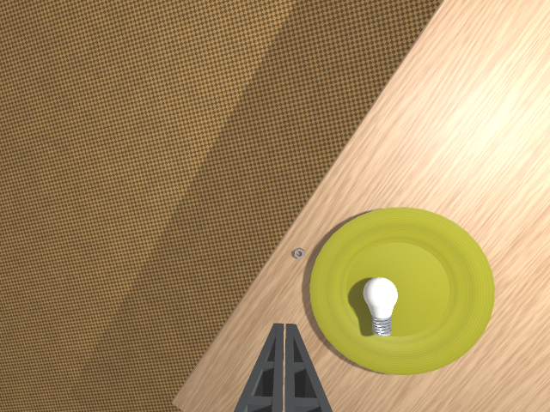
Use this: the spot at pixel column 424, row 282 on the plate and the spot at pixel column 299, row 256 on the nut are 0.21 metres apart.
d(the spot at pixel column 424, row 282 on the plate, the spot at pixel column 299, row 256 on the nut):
0.21 metres
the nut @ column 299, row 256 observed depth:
0.588 metres
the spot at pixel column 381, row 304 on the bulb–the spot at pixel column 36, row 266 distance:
1.969 metres
